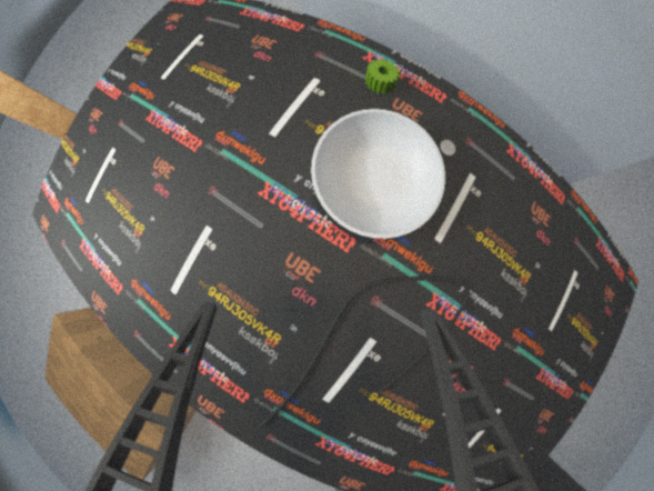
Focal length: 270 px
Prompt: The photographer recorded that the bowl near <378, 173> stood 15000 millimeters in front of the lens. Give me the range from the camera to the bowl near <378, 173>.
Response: About 272 millimeters, going by the photo. Is 15000 millimeters a typo?

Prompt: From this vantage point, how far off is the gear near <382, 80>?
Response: Depth: 255 millimeters.

